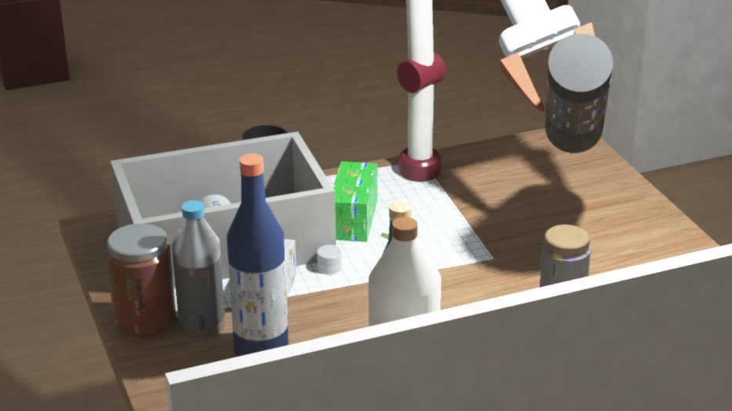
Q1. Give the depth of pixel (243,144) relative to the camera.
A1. 7.5ft

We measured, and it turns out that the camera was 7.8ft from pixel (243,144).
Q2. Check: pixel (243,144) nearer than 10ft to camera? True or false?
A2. true

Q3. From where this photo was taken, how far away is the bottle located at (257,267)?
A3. 6.5ft

